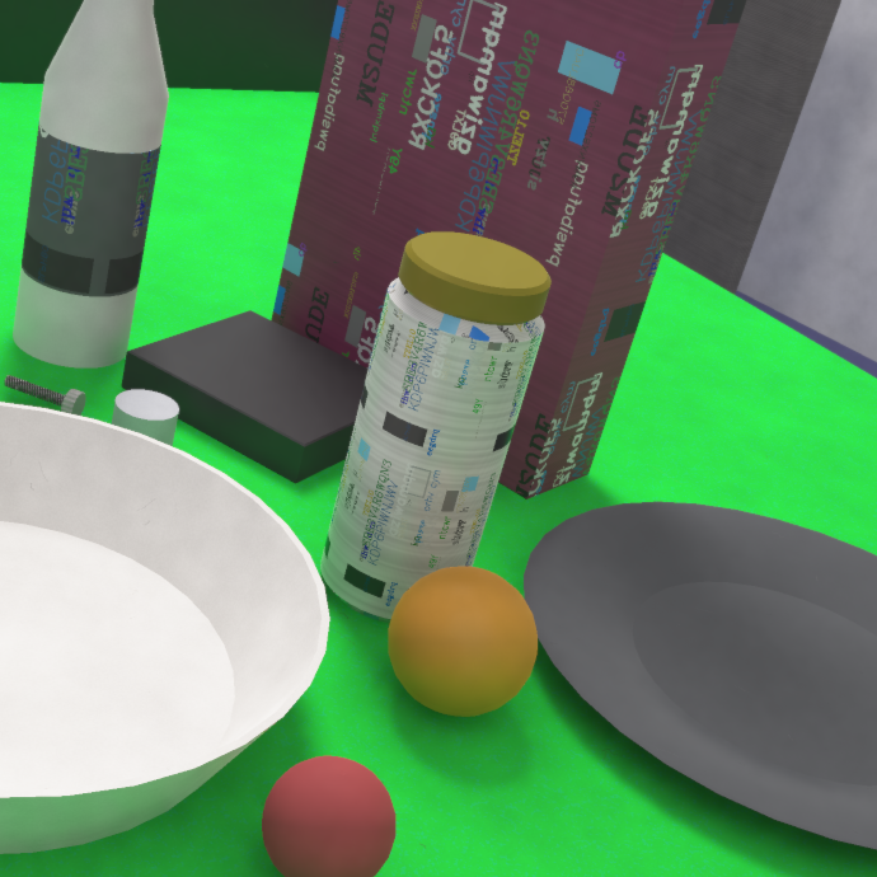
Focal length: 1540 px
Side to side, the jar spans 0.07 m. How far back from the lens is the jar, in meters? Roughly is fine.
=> It's 0.68 m away.
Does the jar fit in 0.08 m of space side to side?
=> yes
